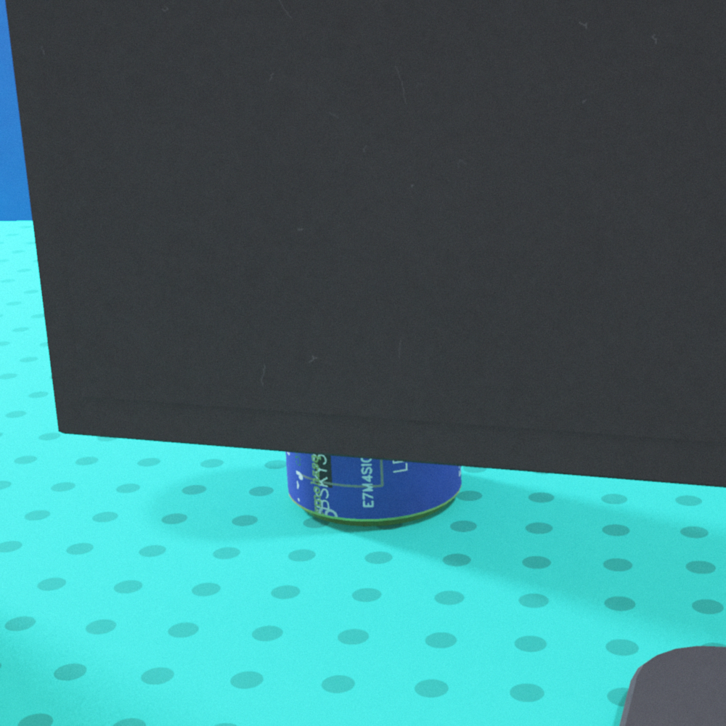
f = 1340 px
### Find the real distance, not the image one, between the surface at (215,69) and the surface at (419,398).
9.4 cm

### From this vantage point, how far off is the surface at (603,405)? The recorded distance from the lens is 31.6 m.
It looks closer to 31.6 cm, so I'd double-check that 31.6 m.

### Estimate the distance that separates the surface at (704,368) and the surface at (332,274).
9.1 cm

